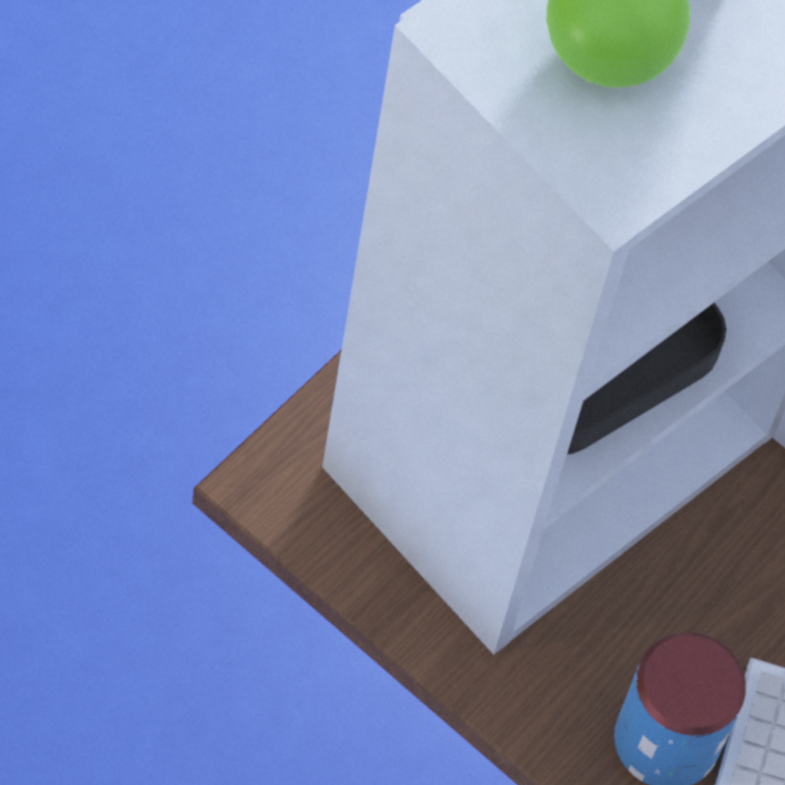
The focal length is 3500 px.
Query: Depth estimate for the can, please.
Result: I'd estimate 2.32 metres.
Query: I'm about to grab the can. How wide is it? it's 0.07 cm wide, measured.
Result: About 0.07 metres, going by the photo. Is 0.07 cm a typo?
